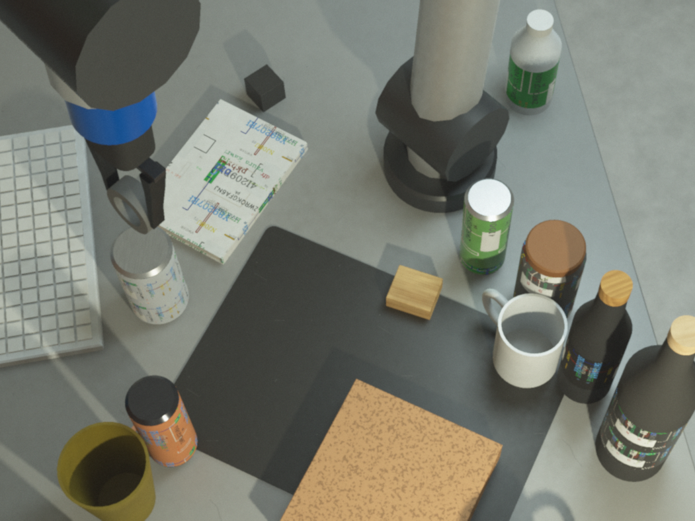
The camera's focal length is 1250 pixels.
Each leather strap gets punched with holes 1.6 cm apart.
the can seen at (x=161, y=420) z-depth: 122 cm
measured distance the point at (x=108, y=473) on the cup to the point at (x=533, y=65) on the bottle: 65.8 cm
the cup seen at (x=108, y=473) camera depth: 131.9 cm
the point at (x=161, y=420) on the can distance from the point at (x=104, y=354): 20.9 cm
